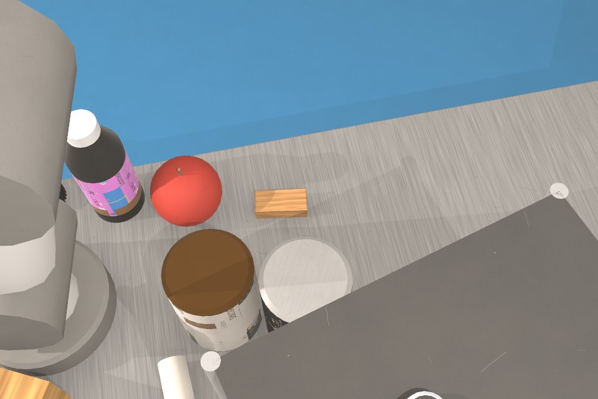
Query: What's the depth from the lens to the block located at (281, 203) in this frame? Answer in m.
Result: Estimated at 0.67 meters.
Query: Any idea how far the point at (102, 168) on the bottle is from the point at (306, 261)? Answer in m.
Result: Looks like 0.2 meters.
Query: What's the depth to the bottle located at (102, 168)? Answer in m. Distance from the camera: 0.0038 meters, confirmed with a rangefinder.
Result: About 0.6 meters, going by the photo. Is 0.0038 meters a typo?
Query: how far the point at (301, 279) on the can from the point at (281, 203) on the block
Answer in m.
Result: Just about 0.15 meters.
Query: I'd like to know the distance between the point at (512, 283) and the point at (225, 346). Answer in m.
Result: Approximately 0.34 meters.
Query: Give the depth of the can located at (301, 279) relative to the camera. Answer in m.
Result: Looks like 0.54 meters.
